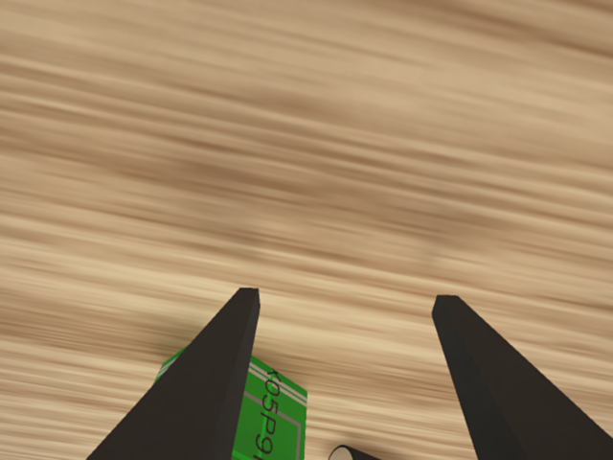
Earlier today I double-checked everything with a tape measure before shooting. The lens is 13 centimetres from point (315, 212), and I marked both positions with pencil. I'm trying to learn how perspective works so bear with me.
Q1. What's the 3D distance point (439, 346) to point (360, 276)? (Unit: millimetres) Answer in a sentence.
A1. As the crow flies, point (439, 346) to point (360, 276) is 67 mm.

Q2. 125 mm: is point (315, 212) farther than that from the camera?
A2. yes

